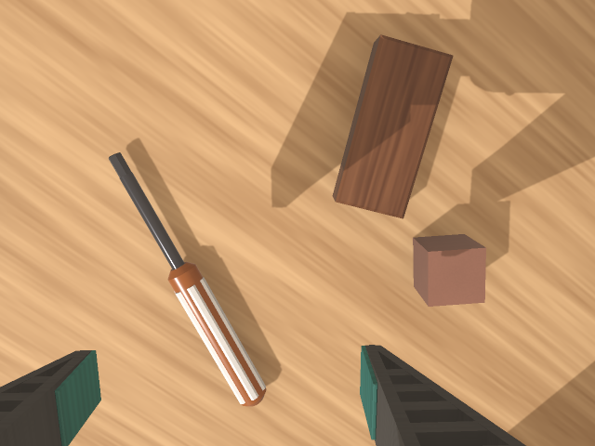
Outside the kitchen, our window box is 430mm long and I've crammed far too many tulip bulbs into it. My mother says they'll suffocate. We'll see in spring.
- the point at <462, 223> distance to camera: 210mm
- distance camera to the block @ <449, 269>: 188mm
